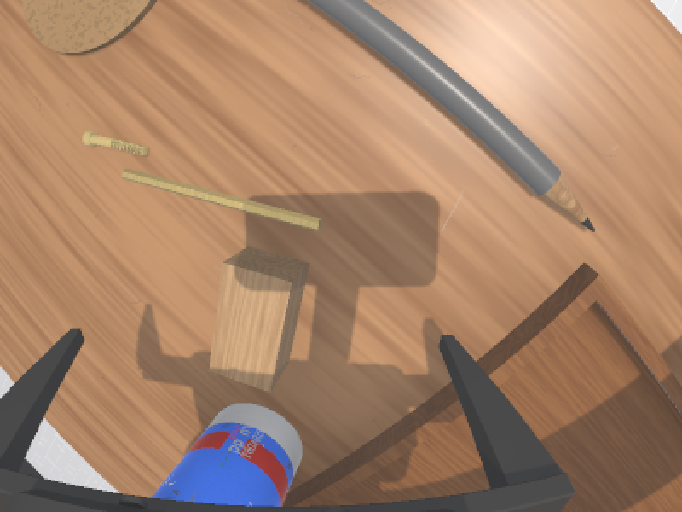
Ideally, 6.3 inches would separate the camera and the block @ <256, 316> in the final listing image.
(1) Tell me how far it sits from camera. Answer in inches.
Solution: around 5.7 inches
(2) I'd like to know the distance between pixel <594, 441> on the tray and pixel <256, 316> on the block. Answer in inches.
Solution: around 5.7 inches
